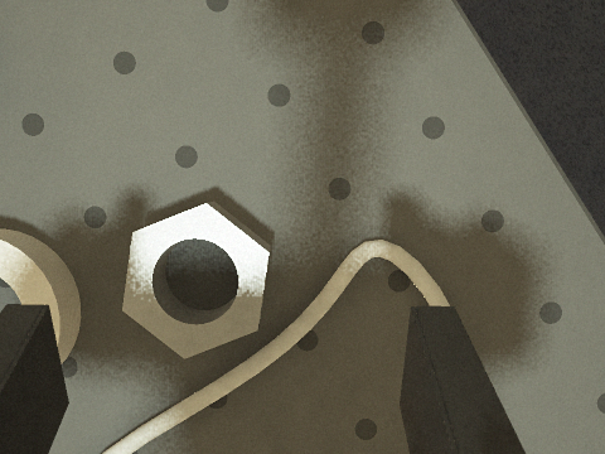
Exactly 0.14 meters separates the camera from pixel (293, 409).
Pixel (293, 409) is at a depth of 0.14 meters.
